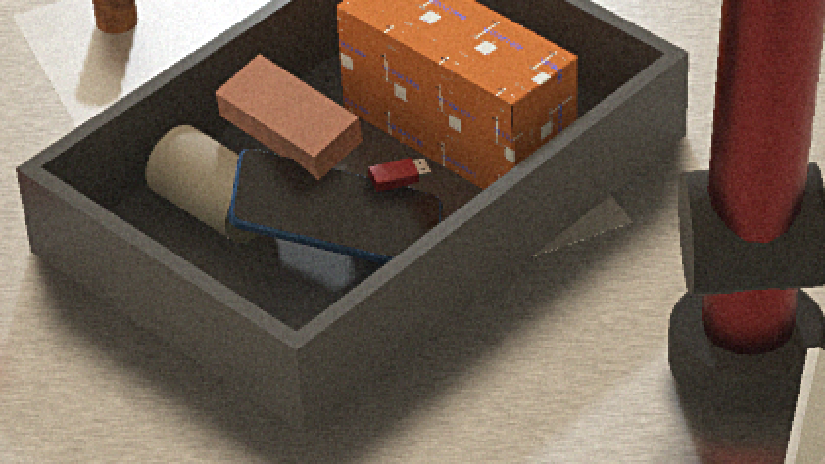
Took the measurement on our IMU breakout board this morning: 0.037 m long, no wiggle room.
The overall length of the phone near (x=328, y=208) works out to 0.13 m.
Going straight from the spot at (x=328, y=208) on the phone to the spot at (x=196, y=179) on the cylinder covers 0.09 m.
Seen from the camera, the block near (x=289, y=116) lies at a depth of 1.9 m.
